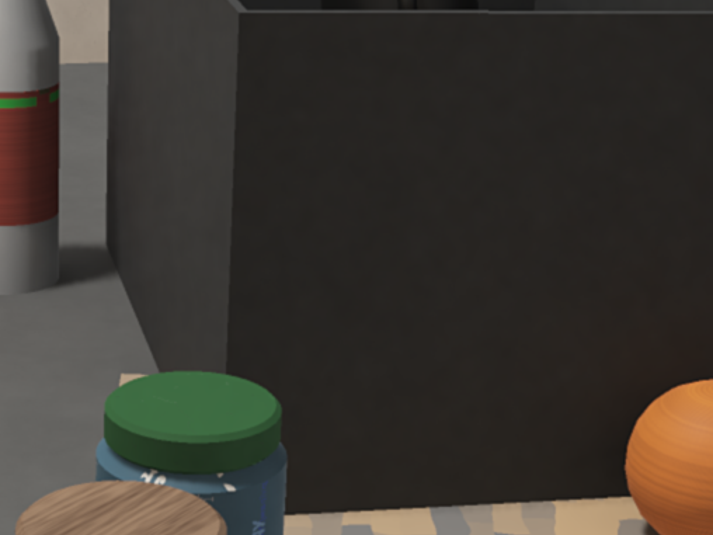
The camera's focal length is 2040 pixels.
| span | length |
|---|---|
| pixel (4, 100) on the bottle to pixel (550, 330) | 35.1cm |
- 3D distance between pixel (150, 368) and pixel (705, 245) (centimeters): 29.2
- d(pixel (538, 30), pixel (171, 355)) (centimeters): 25.5
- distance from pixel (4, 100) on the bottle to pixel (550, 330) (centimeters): 35.1
